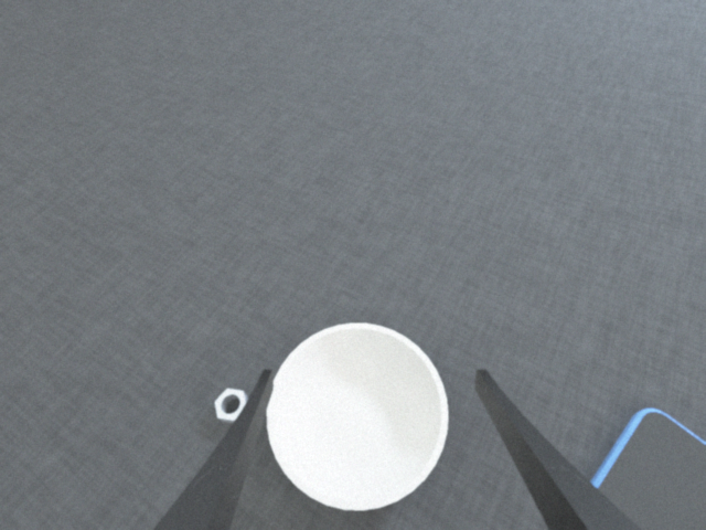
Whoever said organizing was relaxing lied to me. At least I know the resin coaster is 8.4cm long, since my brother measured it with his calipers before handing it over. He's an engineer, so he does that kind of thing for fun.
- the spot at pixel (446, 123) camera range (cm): 36.8
